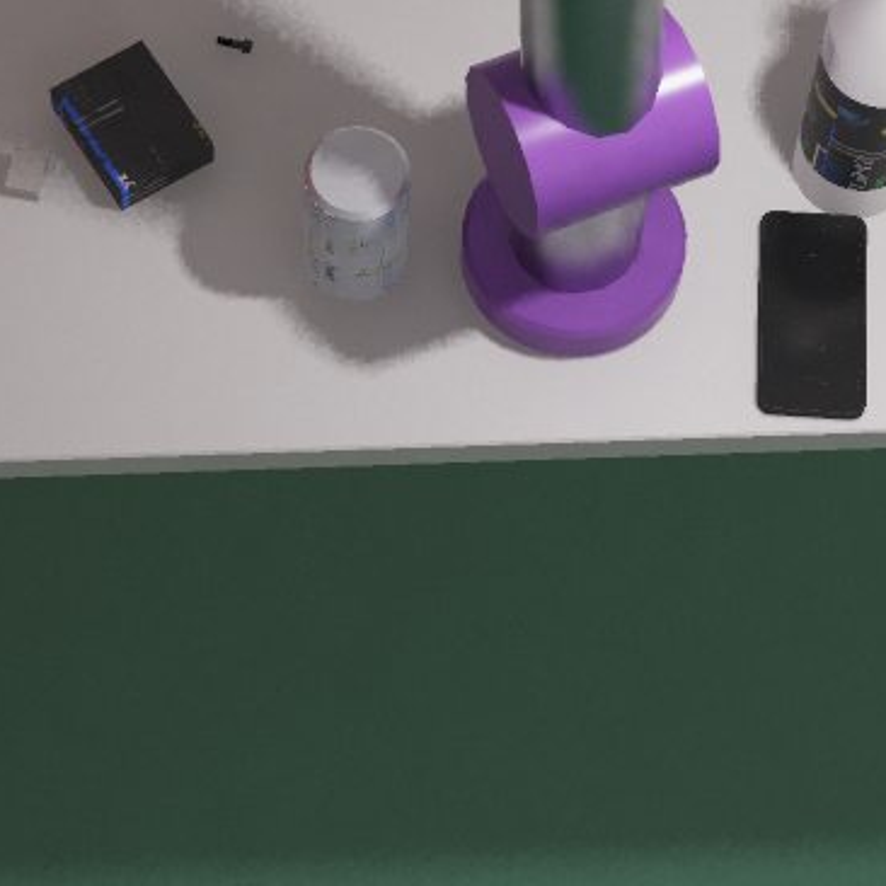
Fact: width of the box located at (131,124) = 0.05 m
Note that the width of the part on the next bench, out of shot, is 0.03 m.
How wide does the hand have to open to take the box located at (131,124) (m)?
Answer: 0.05
